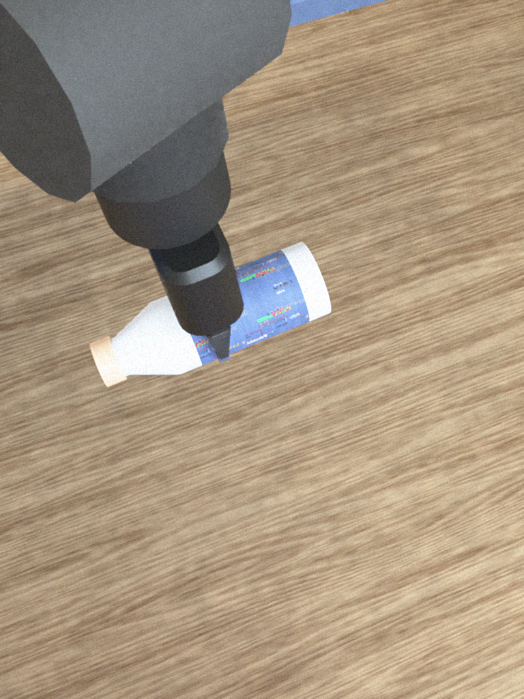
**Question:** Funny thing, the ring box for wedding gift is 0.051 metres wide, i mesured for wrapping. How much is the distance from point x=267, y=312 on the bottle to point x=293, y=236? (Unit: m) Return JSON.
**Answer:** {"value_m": 1.136}

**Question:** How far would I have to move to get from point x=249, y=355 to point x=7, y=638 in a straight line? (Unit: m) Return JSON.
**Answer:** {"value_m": 0.583}

